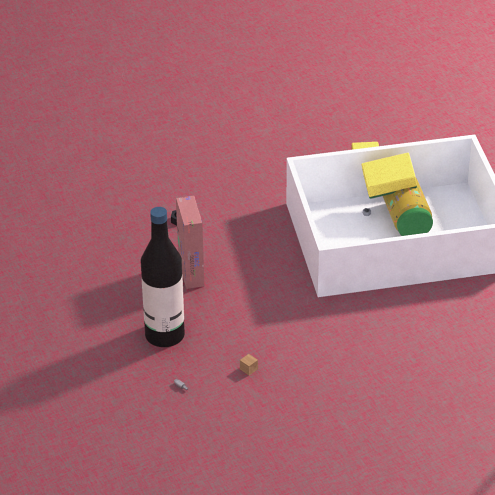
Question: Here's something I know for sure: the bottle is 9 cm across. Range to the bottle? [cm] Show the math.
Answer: True span ~ 9.0 cm (from the question)
Edges: (142, 278), (182, 275)
Apparent span = sqrt((182 - 142)**2 + (278 - 275)**2) = 40 px
Focal length ~ 1760 px
Depth = focal length * true span / apparent span = 1760 * 9.0 / 40 = 396.0 cm
